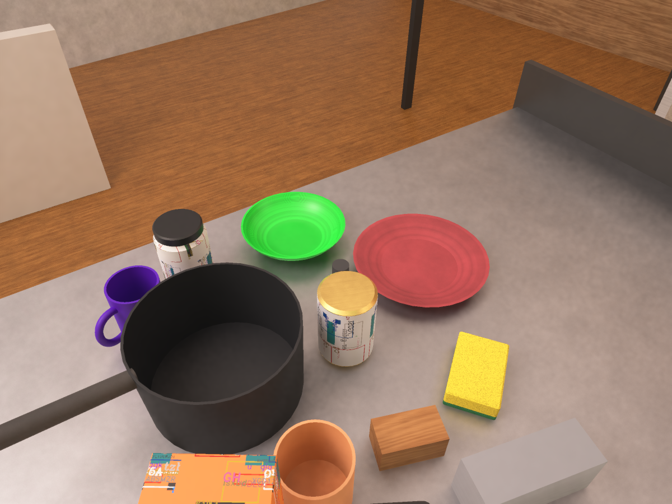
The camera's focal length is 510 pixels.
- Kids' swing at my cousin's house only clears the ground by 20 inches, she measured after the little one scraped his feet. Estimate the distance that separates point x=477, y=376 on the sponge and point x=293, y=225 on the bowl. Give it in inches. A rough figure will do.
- The distance from point x=477, y=376 on the sponge to point x=293, y=225 on the bowl is 16 inches.
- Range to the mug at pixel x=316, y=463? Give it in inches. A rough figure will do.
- Measured from the camera, the mug at pixel x=316, y=463 is 23 inches away.
